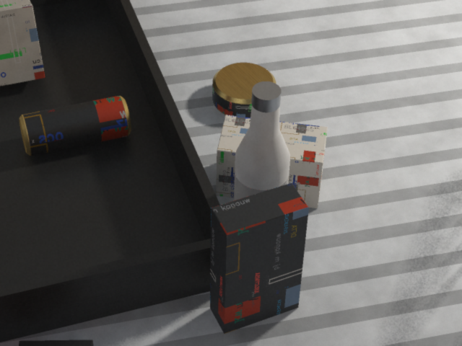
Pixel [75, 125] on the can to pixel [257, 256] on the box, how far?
~35.2cm
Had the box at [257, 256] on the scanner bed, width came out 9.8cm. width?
9.8cm
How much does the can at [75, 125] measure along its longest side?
~13.5cm
